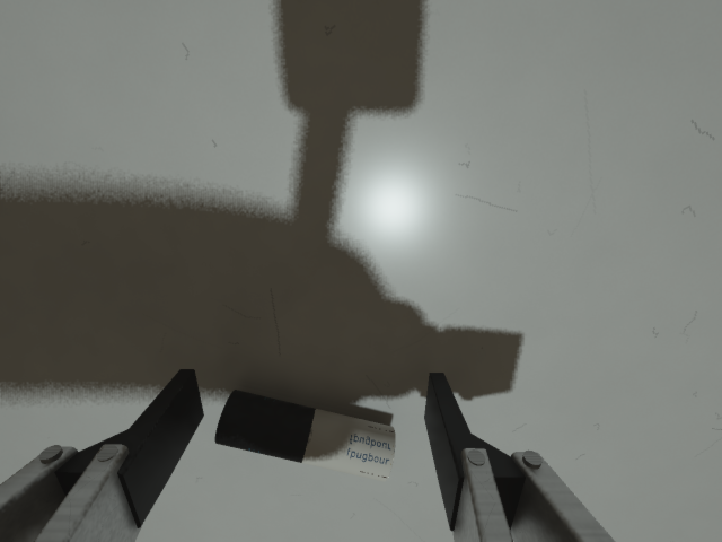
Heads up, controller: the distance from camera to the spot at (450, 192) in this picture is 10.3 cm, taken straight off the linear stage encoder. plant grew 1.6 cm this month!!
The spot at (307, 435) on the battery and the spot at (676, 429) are 14.1 cm apart.
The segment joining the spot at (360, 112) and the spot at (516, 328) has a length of 8.7 cm.
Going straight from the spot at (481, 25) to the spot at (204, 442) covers 17.5 cm.
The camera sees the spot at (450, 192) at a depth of 10.3 cm.
